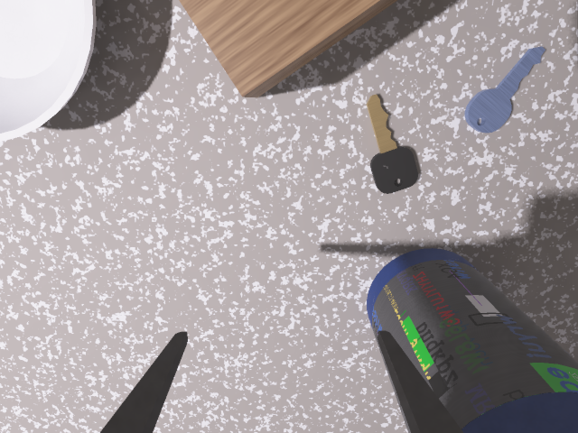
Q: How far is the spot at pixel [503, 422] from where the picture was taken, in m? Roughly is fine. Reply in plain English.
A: It's roughly 0.1 m from the lens.
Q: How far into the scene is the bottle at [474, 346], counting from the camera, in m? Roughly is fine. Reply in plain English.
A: The depth is 0.12 m.
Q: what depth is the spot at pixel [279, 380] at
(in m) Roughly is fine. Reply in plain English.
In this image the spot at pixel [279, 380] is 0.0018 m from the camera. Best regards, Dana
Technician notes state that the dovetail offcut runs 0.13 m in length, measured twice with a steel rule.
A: 0.0018 m can't be right. It looks like about 0.23 m.
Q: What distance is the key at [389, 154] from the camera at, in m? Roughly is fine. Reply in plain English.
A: The camera is 0.18 m from the key at [389, 154].
